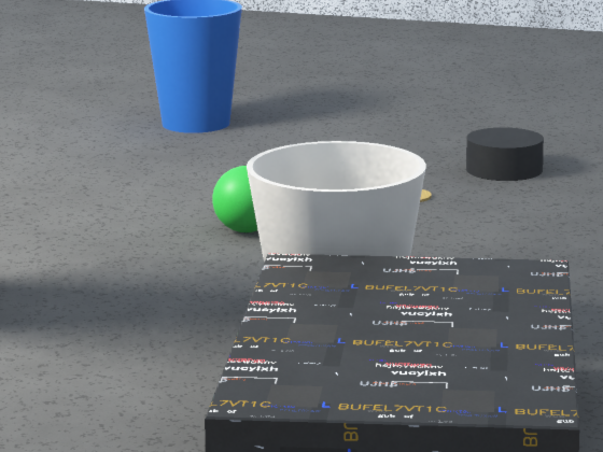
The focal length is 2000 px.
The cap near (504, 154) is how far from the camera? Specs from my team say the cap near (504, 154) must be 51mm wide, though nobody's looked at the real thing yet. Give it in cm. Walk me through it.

Real size ≈ 5.0 cm
Endpoints: (466, 153), (543, 153)
Apparent size = 543 - 466 = 77 px
Distance from the camera = focal length * real size / apparent size = 2000 * 5.0 / 77 = 129.9 cm
